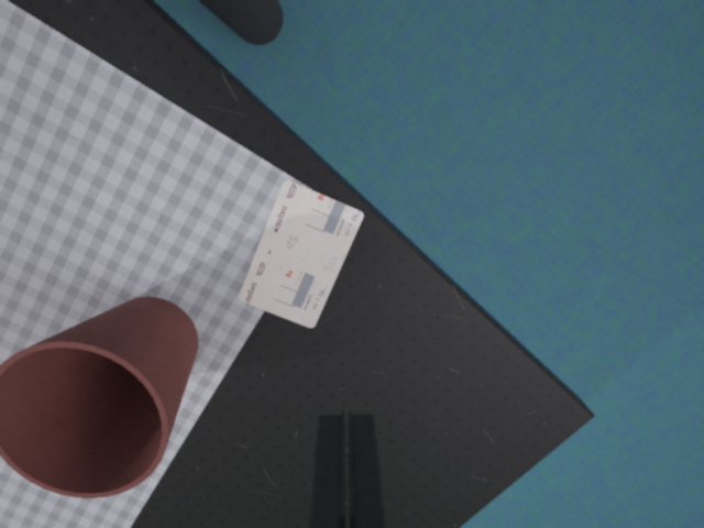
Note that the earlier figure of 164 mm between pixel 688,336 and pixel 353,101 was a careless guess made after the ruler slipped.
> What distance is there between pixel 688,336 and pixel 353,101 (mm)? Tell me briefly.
They're about 852 mm apart.
